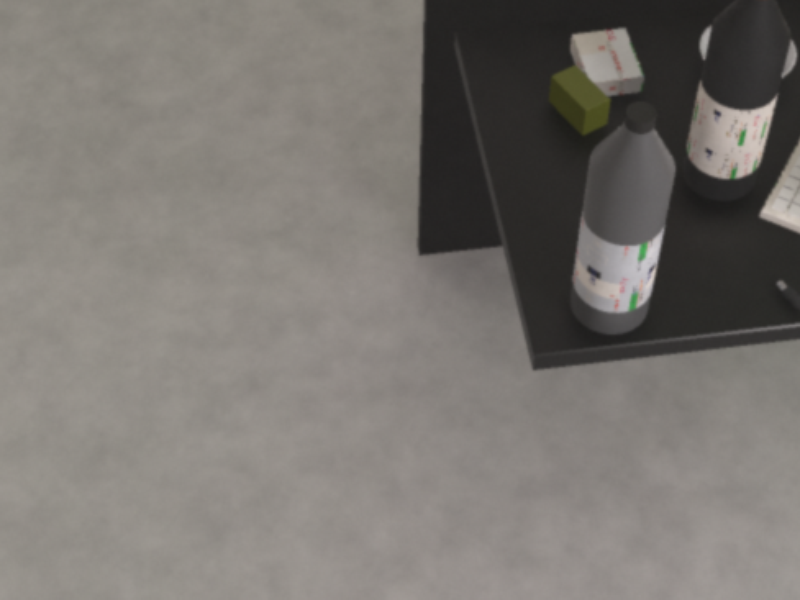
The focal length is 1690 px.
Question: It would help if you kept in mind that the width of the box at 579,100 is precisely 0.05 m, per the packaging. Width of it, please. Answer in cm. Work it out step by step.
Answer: Real size = 5.0 cm, as given
There's nothing to calculate: the width is 5.0 cm.
